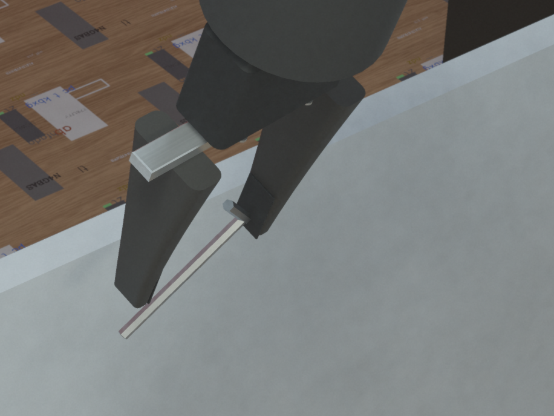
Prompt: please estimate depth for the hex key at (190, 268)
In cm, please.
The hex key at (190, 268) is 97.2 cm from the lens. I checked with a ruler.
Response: 97.2 cm

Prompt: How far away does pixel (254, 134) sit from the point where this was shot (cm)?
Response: 274.4 cm

